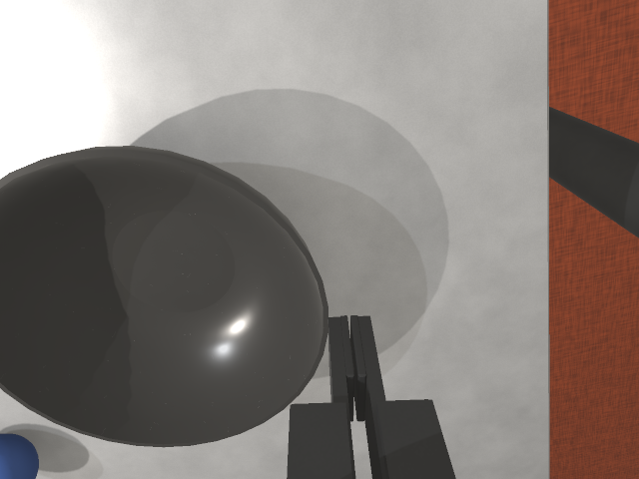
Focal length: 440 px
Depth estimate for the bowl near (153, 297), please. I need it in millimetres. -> 306 millimetres
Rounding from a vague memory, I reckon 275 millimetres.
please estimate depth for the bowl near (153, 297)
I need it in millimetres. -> 306 millimetres
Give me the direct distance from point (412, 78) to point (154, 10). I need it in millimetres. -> 142 millimetres
